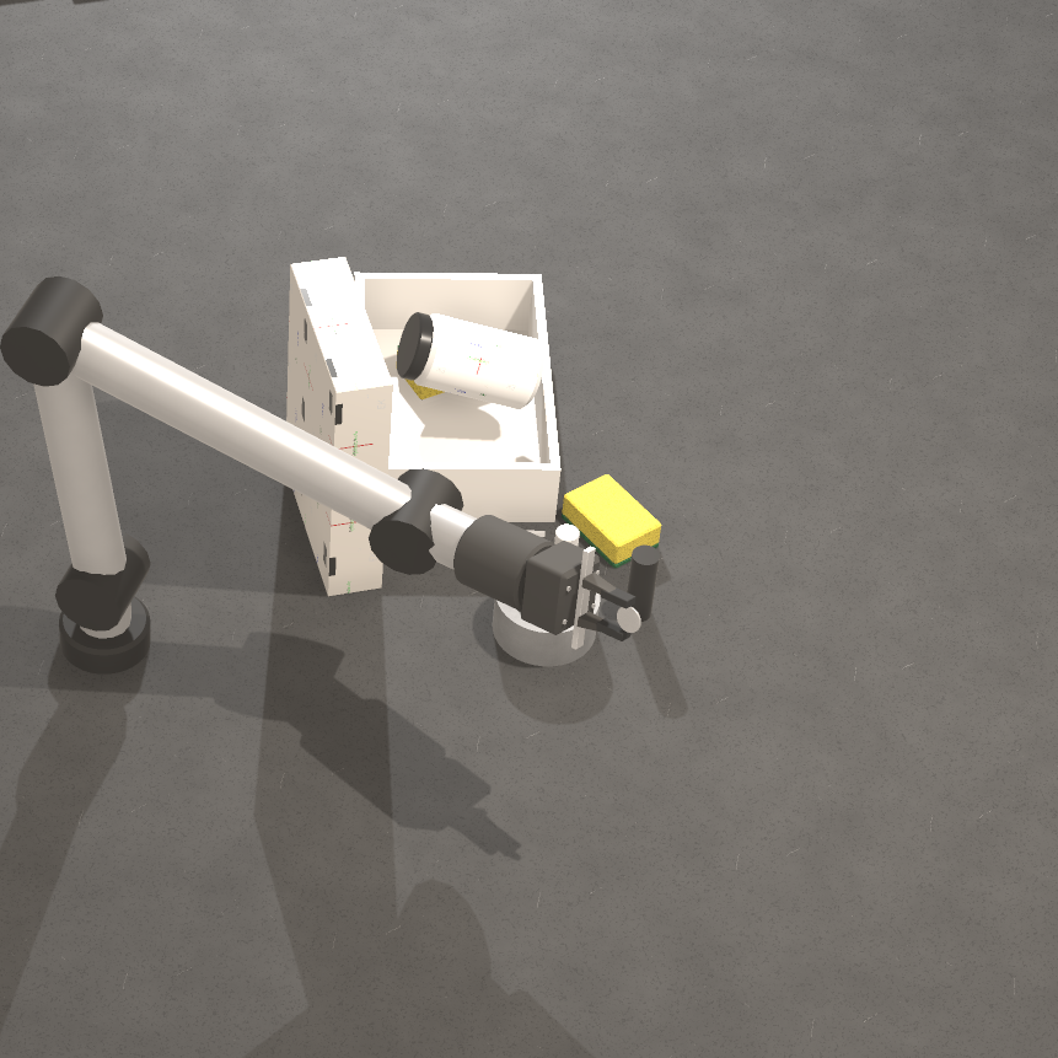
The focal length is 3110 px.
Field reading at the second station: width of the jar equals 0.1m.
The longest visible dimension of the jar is 0.21m.
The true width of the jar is 0.1m.
